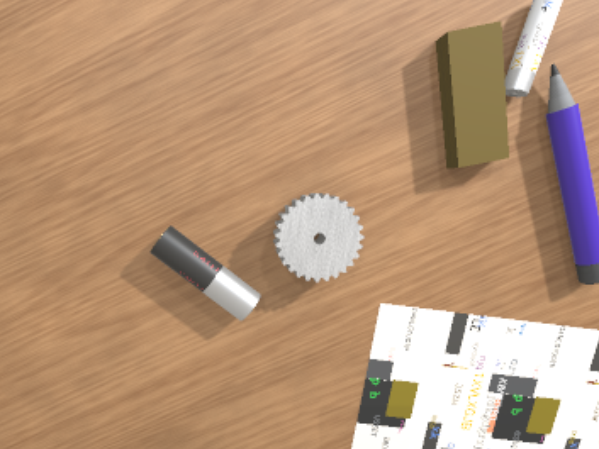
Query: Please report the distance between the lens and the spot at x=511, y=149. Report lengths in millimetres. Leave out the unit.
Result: 301
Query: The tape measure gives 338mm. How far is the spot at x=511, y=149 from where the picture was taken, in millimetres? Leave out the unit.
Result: 338
